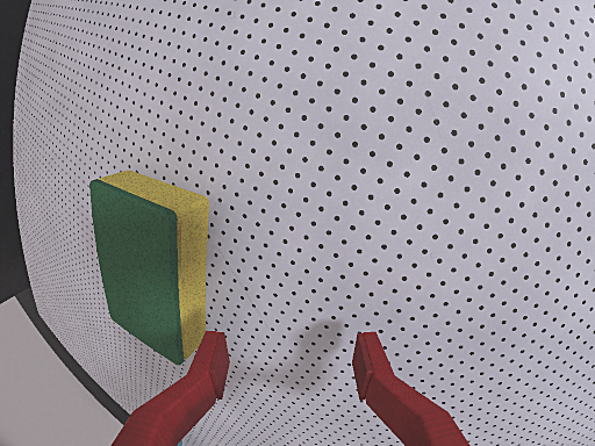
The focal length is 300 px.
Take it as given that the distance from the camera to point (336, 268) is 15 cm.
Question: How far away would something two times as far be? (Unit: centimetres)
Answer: 30 cm

